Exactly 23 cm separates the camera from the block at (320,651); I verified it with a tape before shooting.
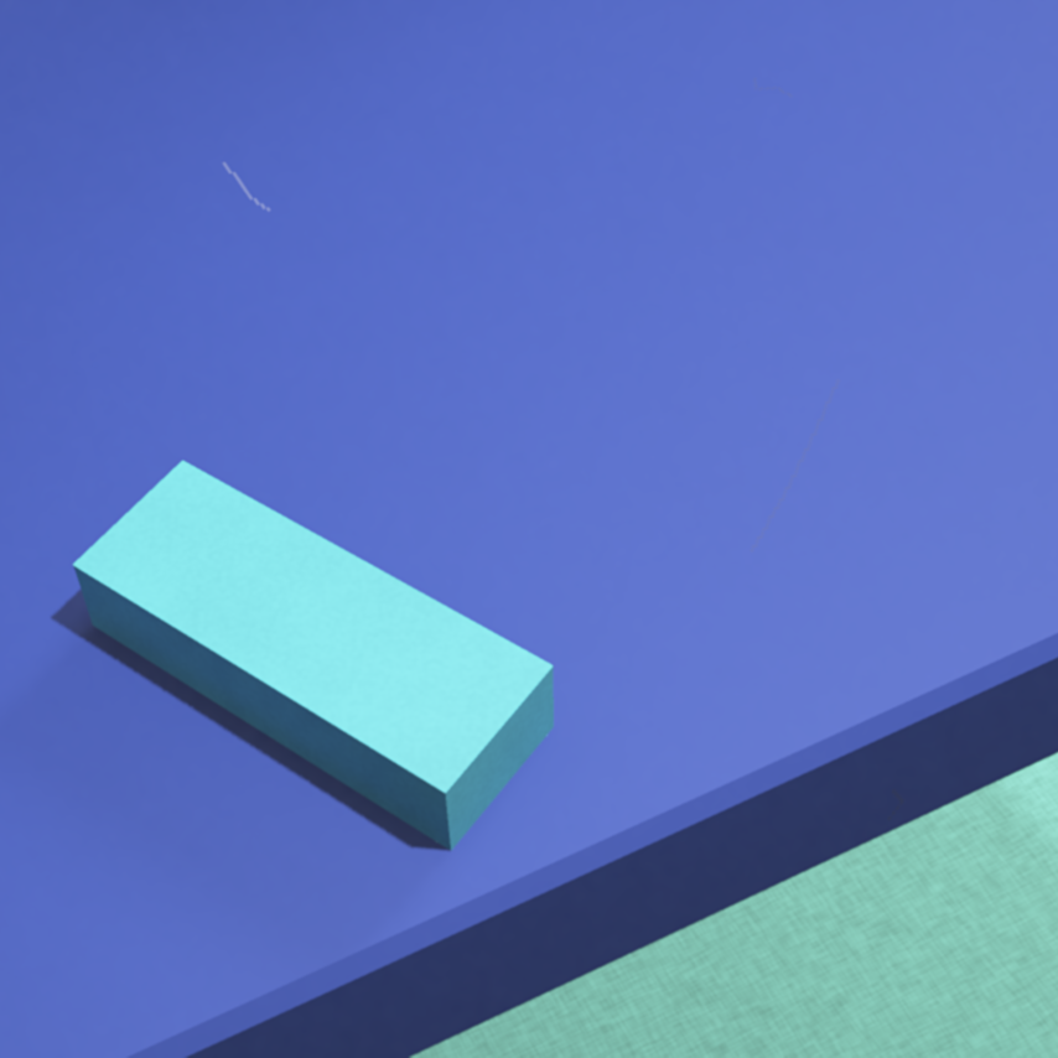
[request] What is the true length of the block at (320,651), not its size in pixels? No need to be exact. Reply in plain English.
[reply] It's 6 cm long.
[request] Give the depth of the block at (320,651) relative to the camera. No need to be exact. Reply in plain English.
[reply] Using the given value, 23 cm.
